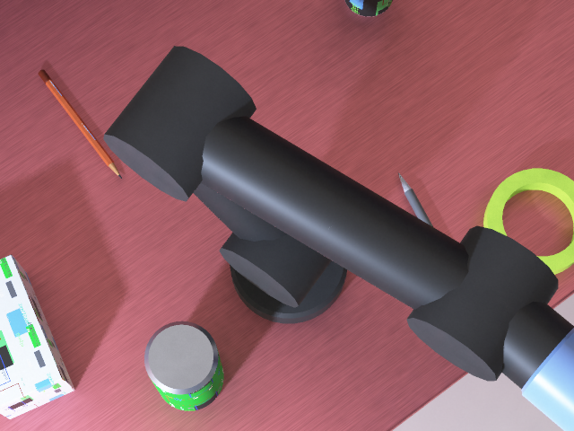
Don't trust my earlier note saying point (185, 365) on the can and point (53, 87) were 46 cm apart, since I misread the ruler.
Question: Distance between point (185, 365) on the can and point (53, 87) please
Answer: About 36.1 cm

